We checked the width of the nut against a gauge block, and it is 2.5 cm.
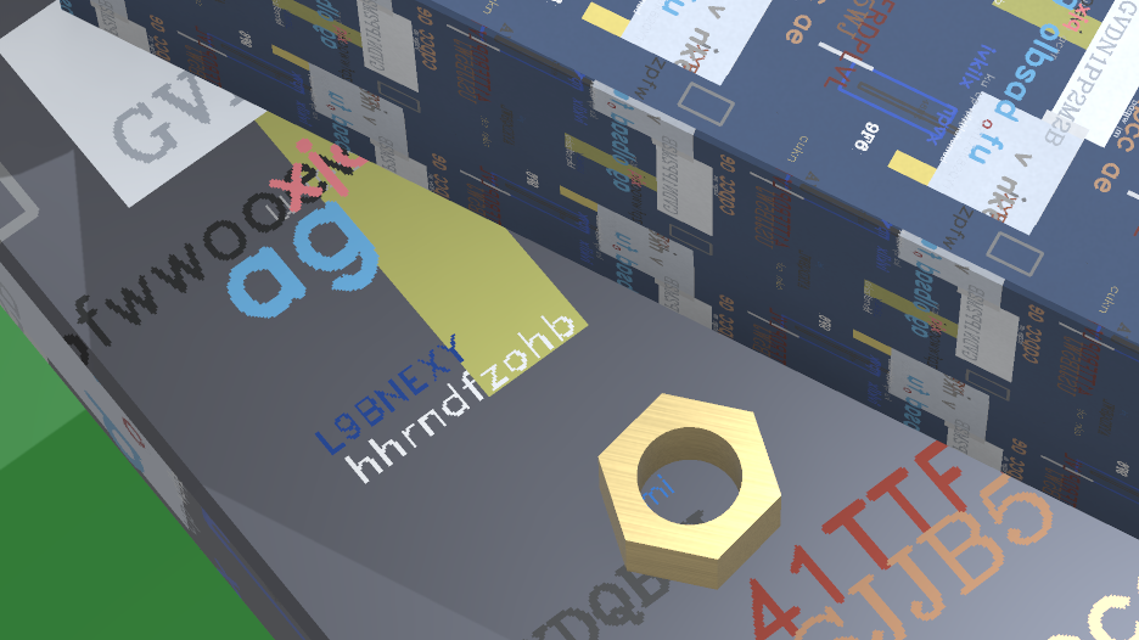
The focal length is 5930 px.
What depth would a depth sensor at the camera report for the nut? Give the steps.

Actual size = 2.5 cm (from the question)
Edge pixels: (610, 518), (769, 464)
Size in pixels = √((769 - 610)² + (518 - 464)²) = 168 px
Depth = focal length · actual size / size in pixels = 5930 · 2.5 / 168 = 88.2 cm
